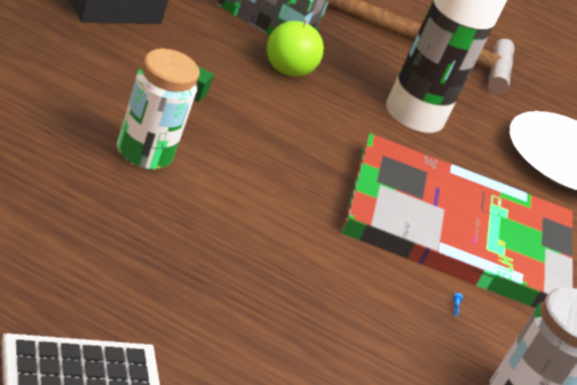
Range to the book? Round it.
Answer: 1.3 meters
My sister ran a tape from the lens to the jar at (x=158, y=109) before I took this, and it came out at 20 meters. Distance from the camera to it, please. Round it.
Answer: About 1.2 meters, going by the photo. Is 20 meters a typo?
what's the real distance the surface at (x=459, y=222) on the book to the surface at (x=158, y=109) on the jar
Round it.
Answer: 0.4 meters
